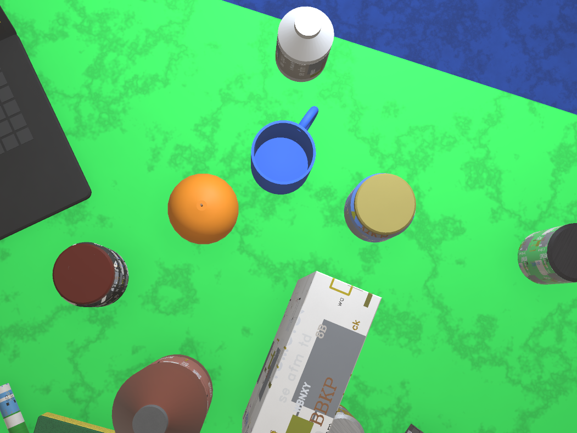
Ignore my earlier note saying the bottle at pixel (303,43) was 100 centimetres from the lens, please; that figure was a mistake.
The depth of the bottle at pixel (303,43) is 104.7 centimetres.
